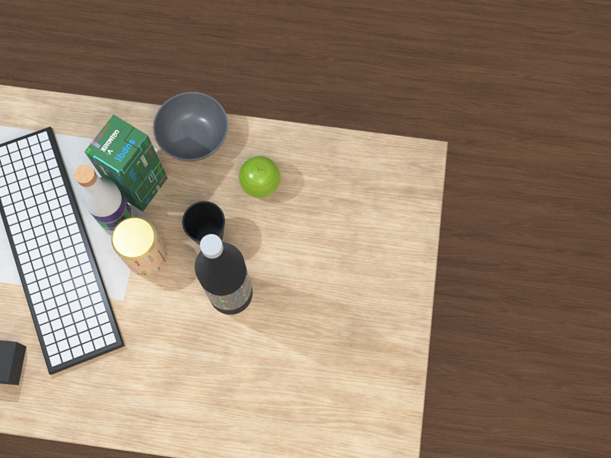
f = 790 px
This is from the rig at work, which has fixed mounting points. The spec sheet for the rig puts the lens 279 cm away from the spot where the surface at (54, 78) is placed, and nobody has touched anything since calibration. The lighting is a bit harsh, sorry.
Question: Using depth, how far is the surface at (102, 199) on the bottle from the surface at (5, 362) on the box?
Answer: around 36 cm

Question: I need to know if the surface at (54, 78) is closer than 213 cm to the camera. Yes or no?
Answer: no

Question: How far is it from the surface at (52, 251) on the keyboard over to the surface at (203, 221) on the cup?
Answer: around 31 cm

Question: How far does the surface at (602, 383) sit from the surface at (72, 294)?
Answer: around 171 cm

